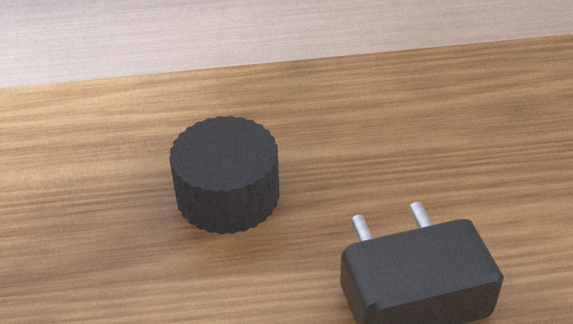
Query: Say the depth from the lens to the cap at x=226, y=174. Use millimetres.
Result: Approximately 248 mm
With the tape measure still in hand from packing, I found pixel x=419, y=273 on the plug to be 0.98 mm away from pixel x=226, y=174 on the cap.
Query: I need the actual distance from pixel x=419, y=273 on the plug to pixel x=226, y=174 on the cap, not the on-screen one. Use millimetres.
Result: I think there's been a mix-up: it looks like 68 mm, not 0.98 mm.
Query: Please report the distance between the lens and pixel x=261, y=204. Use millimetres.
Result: Approximately 254 mm
